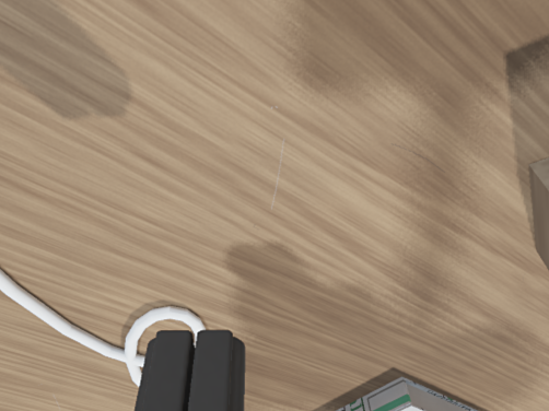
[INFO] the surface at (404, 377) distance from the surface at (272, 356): 2.7 inches
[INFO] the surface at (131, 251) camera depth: 6.1 inches
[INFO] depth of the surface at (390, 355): 8.3 inches
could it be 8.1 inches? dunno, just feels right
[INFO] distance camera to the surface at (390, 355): 8.3 inches
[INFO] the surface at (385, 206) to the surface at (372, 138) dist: 1.1 inches
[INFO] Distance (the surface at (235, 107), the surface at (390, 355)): 5.7 inches
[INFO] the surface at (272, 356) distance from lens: 8.1 inches
